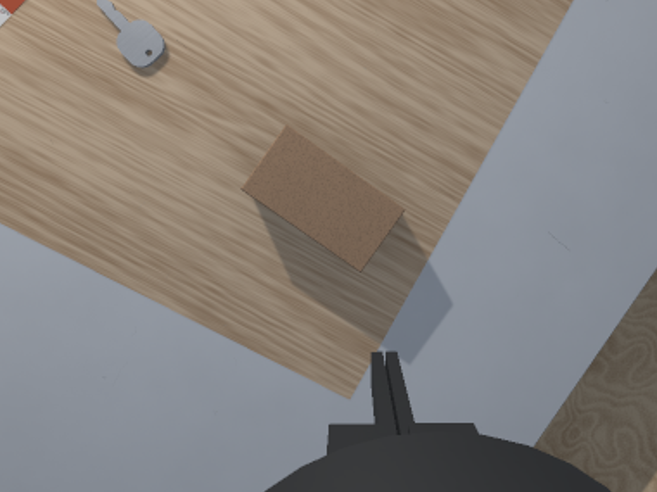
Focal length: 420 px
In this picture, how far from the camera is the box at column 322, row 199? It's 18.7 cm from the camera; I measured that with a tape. It's 18.7 cm, as stated.
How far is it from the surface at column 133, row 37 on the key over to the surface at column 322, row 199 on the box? It comes to 11.6 cm.
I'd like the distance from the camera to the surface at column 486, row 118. That's 20.2 cm.
